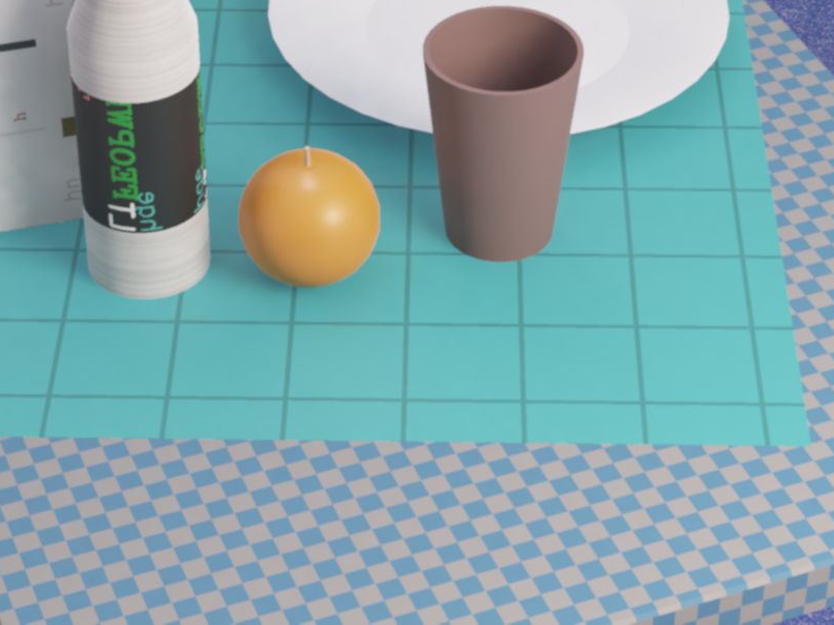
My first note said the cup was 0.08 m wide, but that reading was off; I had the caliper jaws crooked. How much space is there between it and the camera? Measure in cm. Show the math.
Physical span ≈ 6.6 cm
Edges: (433, 142), (571, 124)
Span in pixels = √((571 − 433)² + (142 − 124)²) = 139 px
Focal length ≈ 2700 px
Distance = focal length × physical span ÷ span in pixels = 2700 × 6.6 ÷ 139 = 128.2 cm
